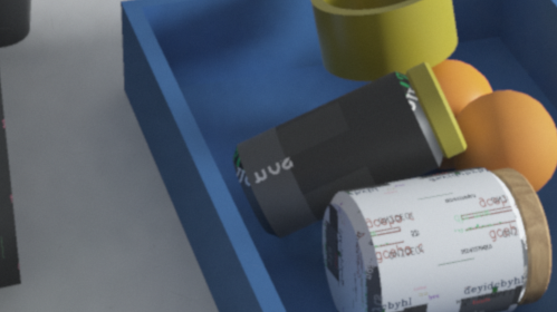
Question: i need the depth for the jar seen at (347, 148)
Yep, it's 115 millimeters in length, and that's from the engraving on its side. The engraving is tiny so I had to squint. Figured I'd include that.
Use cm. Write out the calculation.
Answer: Physical size: about 11.5 cm (as stated)
Opposite edges: (245, 196), (448, 104)
Apparent size = sqrt((448 - 245)^2 + (196 - 104)^2) = 223 px
Focal length: about 1530 px
Distance = focal length * physical size / apparent size = 1530 * 11.5 / 223 = 78.9 cm
